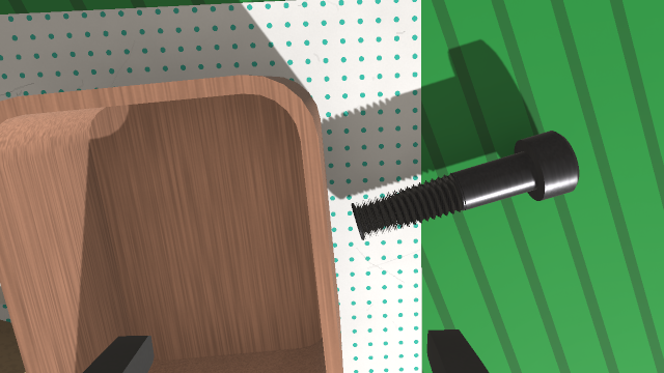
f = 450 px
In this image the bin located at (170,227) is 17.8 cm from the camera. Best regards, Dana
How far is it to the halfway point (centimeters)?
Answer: 8.9 cm
